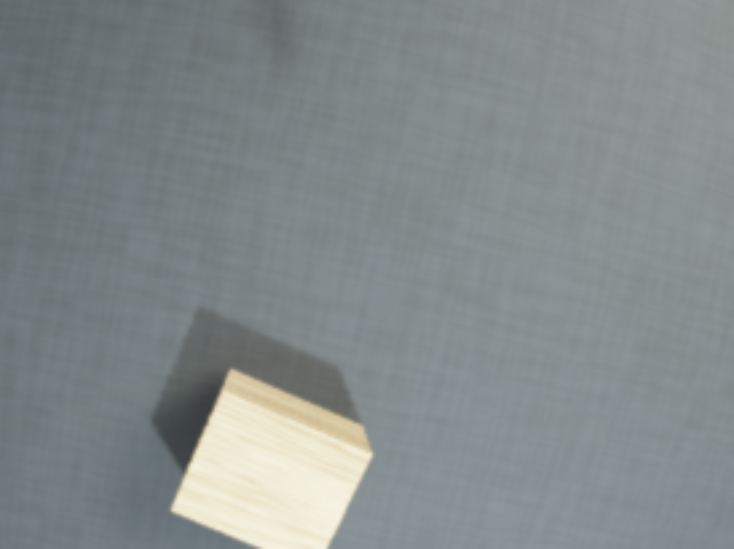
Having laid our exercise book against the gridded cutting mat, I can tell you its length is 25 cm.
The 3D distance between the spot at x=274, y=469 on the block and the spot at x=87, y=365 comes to 7.5 cm.
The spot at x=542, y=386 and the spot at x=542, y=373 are 0.5 cm apart.
